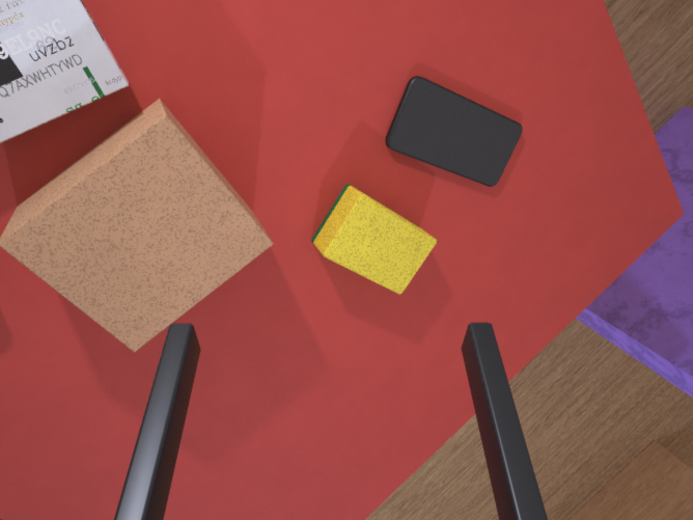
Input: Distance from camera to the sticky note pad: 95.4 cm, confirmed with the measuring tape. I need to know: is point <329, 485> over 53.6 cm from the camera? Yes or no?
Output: Yes.
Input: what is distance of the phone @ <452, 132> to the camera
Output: Approx. 49.4 cm.
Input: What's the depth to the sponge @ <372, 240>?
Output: Approx. 47.5 cm.
